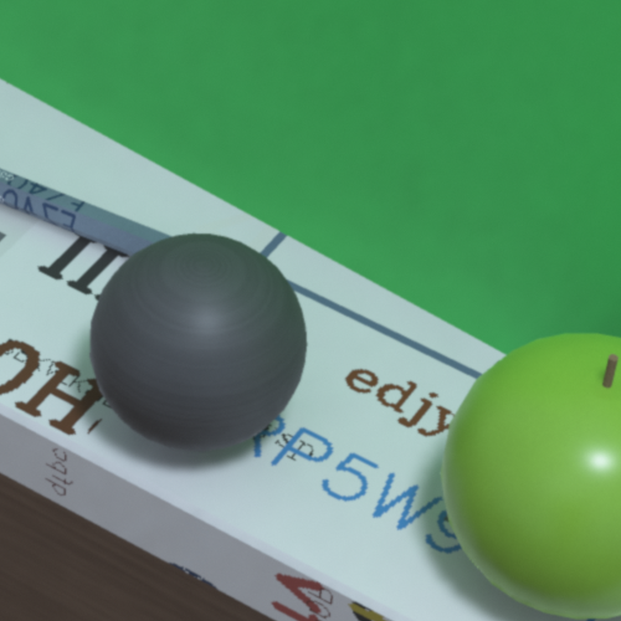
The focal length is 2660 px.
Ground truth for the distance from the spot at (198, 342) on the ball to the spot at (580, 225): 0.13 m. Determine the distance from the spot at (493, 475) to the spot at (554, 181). 0.11 m
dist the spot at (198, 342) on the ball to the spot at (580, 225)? 0.13 m
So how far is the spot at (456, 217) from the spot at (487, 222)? 0.012 m
